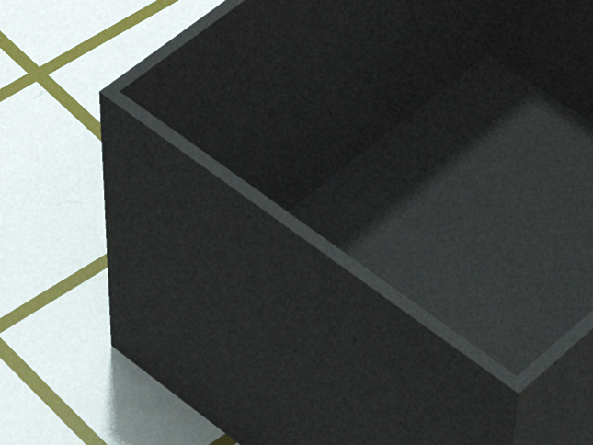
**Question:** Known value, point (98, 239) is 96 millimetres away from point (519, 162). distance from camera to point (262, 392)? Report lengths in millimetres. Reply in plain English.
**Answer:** It's 608 millimetres away.

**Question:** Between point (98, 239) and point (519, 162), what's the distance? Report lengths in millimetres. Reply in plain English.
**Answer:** I get 96 millimetres.

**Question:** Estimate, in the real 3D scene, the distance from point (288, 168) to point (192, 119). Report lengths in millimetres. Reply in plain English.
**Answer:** It comes to 48 millimetres.

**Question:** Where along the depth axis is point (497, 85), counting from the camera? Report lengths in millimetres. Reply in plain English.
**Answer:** The camera is 693 millimetres from point (497, 85).

